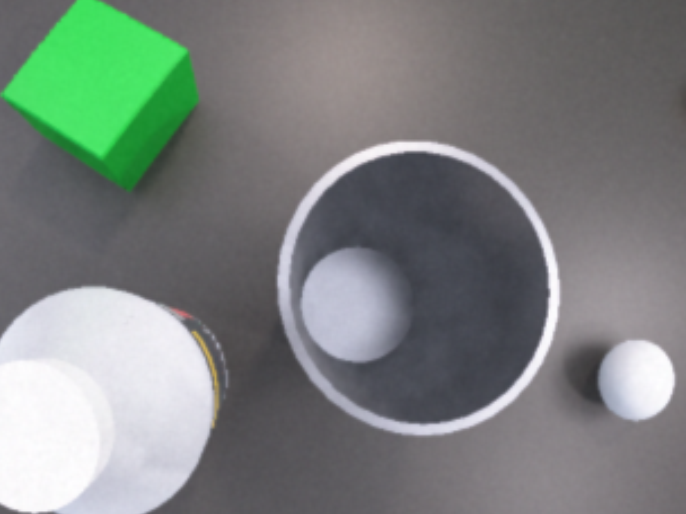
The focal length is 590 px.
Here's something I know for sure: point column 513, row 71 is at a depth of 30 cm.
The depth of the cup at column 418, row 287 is 26 cm.
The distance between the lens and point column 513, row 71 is 30 cm.
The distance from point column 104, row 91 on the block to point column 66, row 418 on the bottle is 15 cm.
